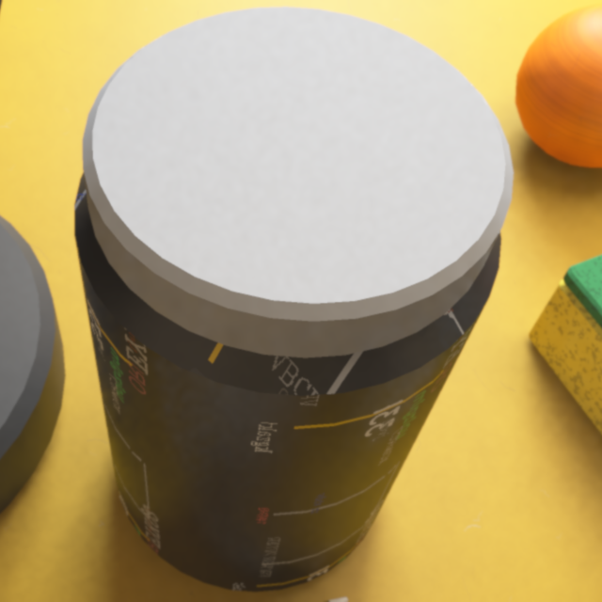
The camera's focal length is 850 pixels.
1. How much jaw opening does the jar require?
Approximately 73 millimeters.
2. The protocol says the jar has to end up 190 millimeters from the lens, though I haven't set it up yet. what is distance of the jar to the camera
I'd say 134 millimeters.
